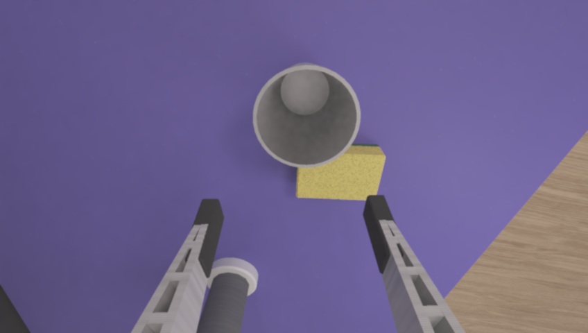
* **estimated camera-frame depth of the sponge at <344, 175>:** 31.2 cm
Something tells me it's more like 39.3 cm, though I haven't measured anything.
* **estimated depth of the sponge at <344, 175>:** 31.2 cm
